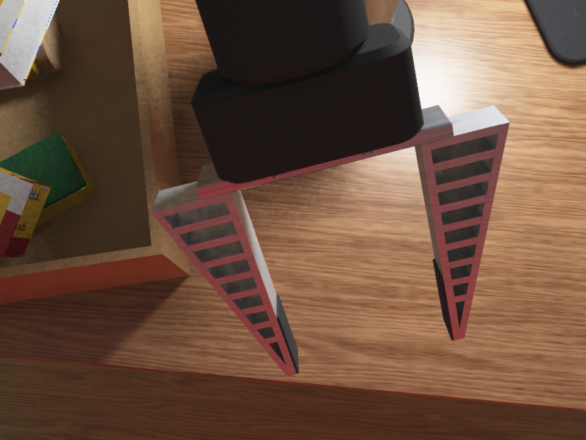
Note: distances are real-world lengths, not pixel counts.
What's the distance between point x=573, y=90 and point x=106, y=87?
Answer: 48.3 cm
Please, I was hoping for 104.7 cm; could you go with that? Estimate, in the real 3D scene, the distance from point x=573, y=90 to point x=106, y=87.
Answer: 48.3 cm
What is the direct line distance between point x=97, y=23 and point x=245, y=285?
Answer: 47.9 cm
